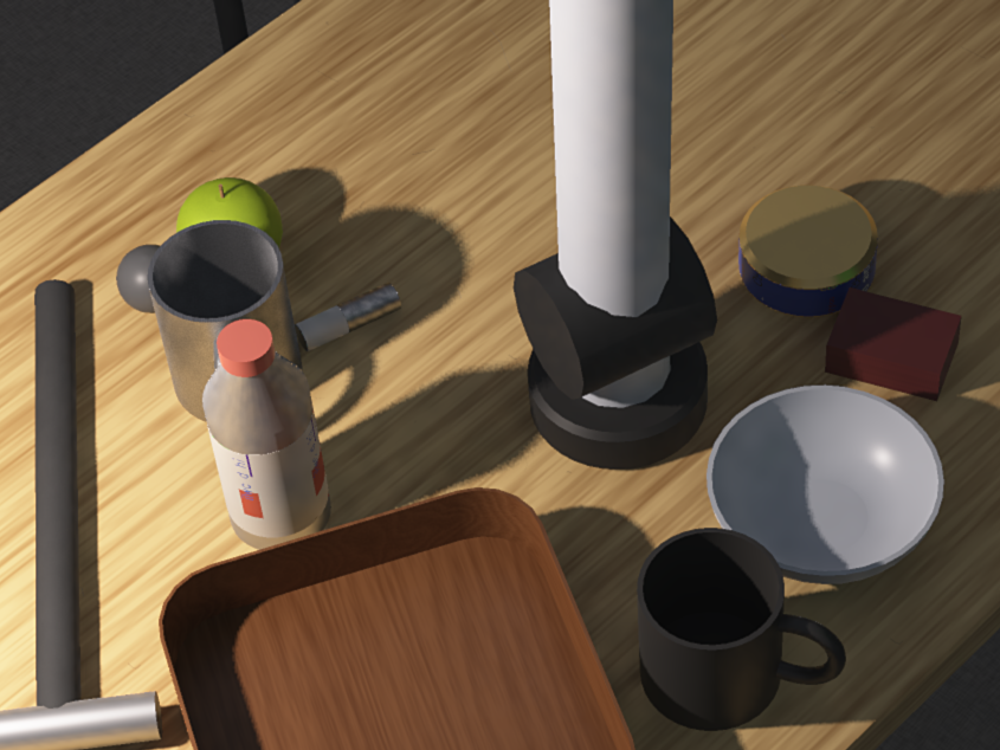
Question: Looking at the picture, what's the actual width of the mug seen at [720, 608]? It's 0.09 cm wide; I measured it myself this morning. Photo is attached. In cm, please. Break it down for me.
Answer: 0.09 cm can't be right, so I'll go by the picture.
Distance ≈ 147.8 cm
Endpoints: (640, 664), (784, 592)
Size in the image = √((784 − 640)² + (664 − 592)²) = 161 px
Focal length ≈ 2720 px
Physical size = distance × size in the image / focal length = 147.8 × 161 / 2720 = 8.7 cm
